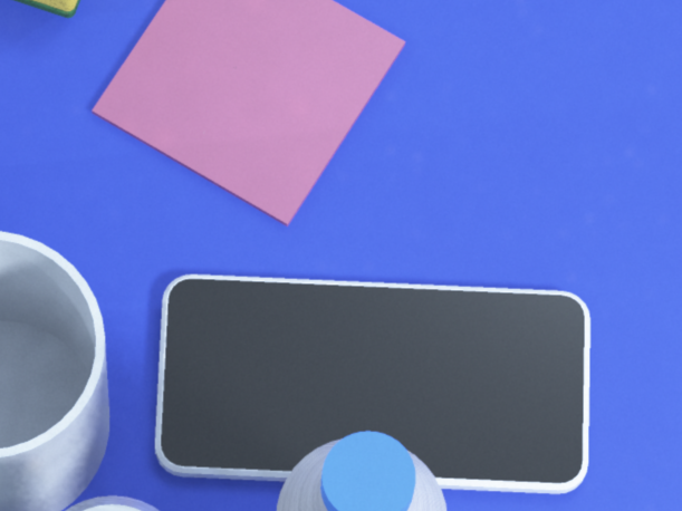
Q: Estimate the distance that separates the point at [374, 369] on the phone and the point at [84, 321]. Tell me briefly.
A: About 0.12 m, straight-line.
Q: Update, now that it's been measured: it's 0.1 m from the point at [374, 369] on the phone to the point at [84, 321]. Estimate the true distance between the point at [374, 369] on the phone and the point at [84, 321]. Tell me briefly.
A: It comes to 0.1 m.
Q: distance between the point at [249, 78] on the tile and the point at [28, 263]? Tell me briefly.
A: 0.12 m
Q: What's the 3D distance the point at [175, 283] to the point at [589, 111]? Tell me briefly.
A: 0.15 m
